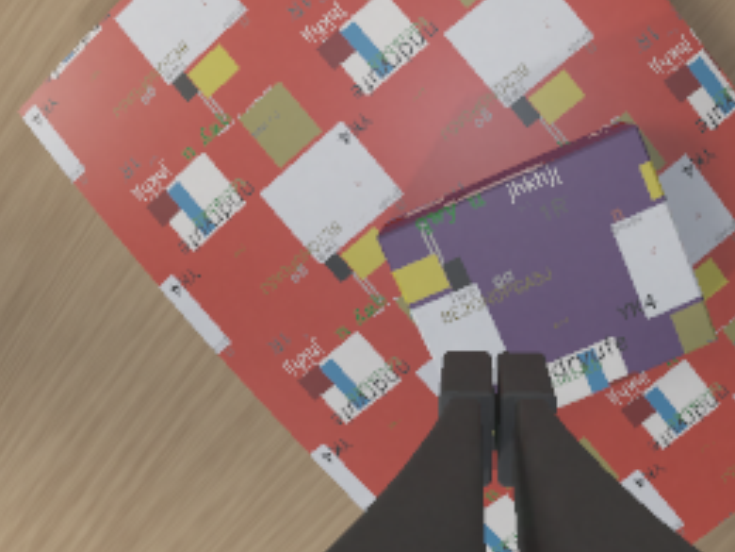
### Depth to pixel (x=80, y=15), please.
9.2 in

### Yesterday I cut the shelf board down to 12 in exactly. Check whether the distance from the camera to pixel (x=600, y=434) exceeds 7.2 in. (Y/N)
Y

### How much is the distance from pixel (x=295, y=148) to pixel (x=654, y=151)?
3.7 in

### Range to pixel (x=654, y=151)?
7.9 in

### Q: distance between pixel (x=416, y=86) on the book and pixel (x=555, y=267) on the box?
2.3 in

